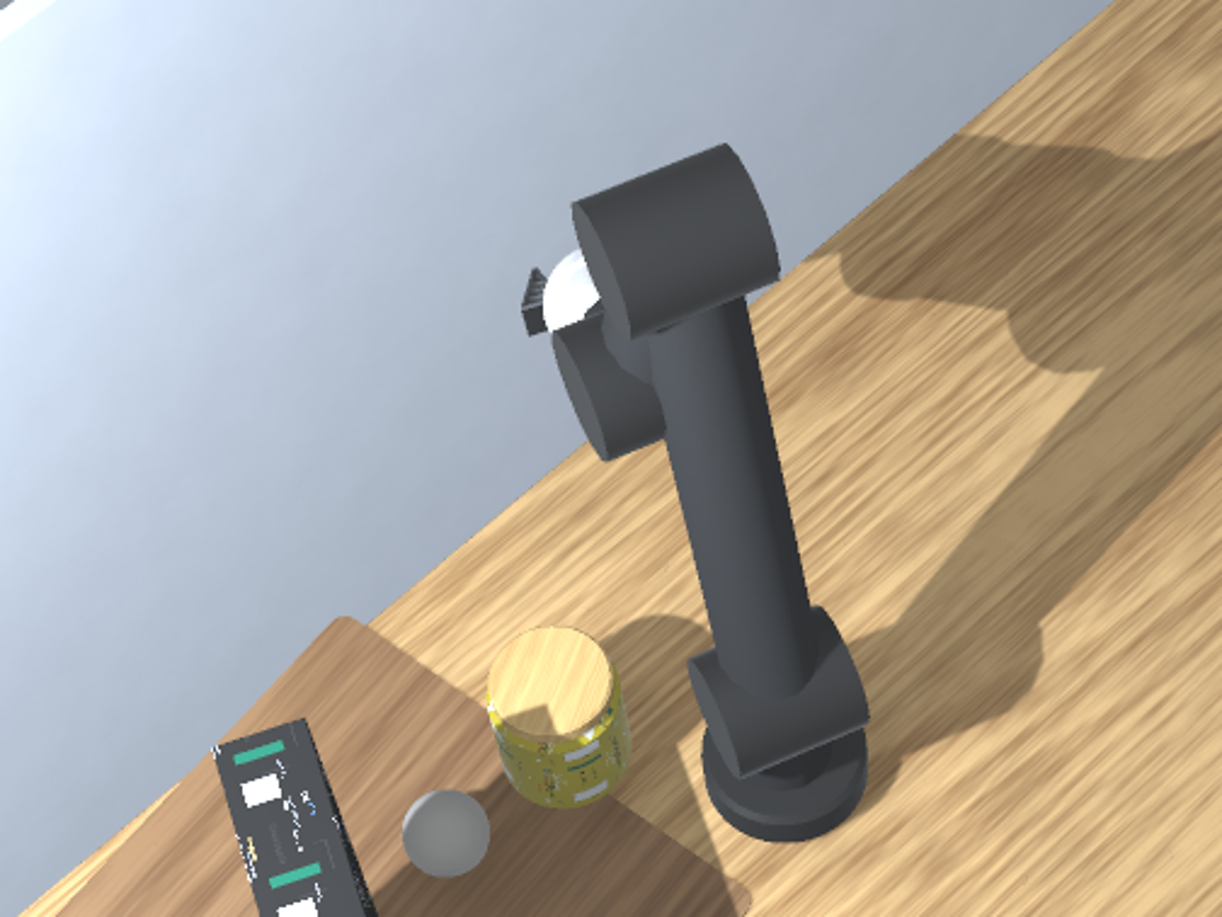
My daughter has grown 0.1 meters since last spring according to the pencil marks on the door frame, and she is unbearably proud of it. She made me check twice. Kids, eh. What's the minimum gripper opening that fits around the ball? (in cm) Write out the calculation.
Distance ~ 210.7 cm
Edge pixels: (403, 833), (488, 833)
Size in the image = 488 - 403 = 85 px
Focal length ~ 3300 px
True size = distance * size in the image / focal length = 210.7 * 85 / 3300 = 5.4 cm
